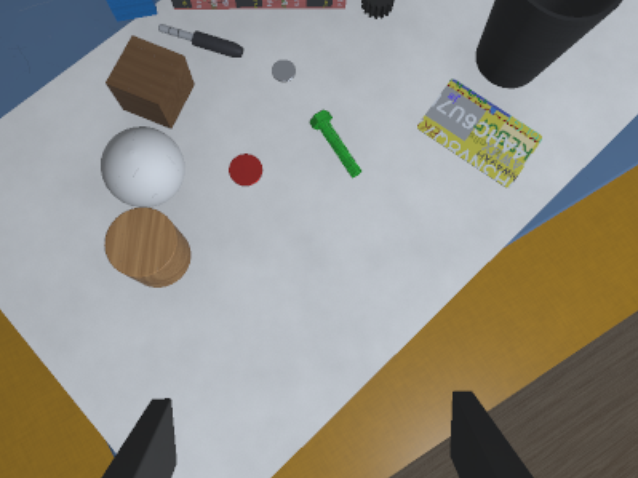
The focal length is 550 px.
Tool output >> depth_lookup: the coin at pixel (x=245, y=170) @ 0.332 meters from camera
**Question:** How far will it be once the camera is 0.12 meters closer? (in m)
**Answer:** 0.212 meters.

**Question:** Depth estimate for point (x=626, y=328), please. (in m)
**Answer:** 0.97 meters.

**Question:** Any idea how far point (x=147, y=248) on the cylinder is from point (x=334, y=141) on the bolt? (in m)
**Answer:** 0.127 meters.

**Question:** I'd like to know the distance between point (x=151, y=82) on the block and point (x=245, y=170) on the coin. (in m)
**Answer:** 0.073 meters.

